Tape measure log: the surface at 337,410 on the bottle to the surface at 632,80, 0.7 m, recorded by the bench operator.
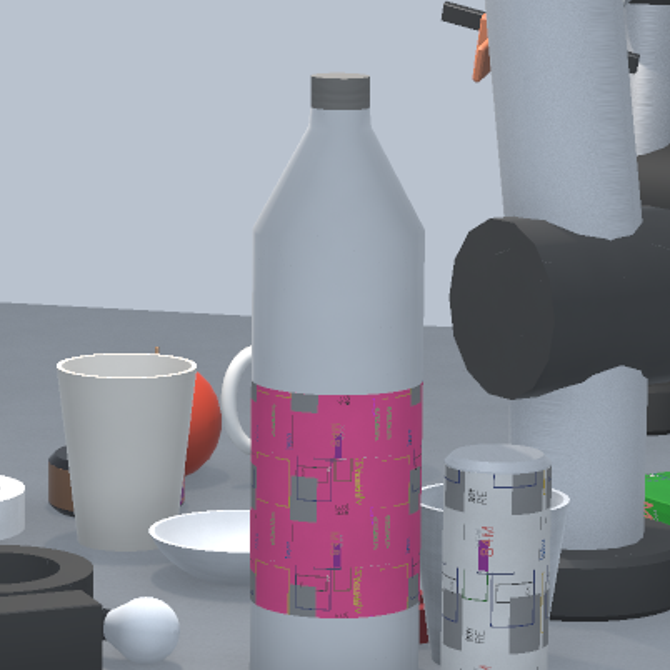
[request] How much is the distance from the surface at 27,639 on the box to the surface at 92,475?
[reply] about 0.3 m
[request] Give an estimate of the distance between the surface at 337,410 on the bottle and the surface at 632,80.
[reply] 0.7 m
